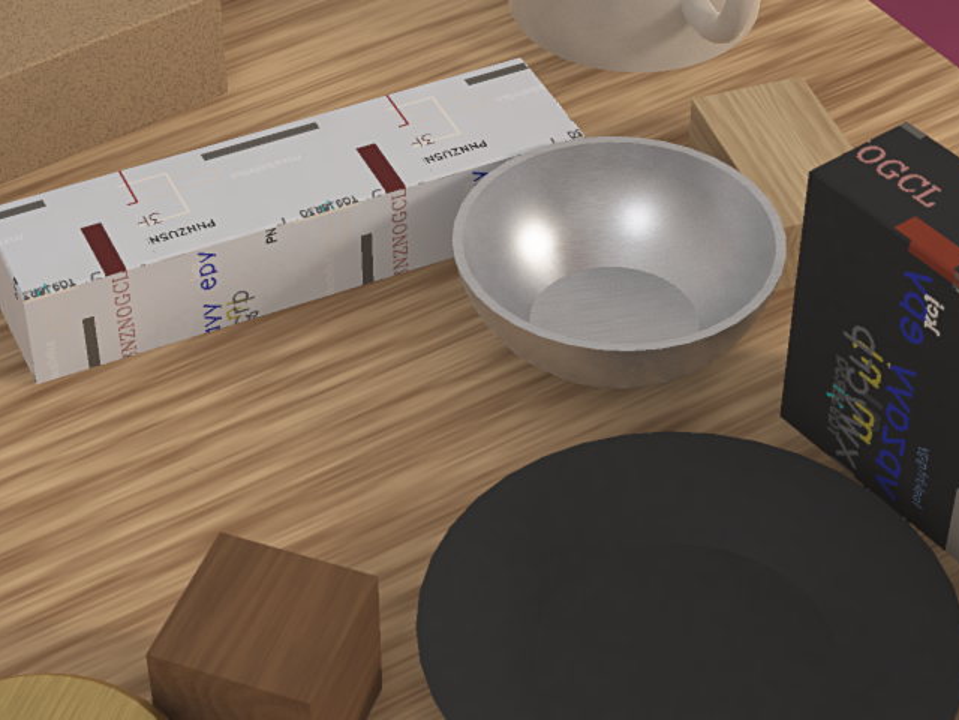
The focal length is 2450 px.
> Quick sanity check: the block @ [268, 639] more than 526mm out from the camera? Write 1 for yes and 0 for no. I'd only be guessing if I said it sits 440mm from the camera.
1
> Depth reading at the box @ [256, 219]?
757mm
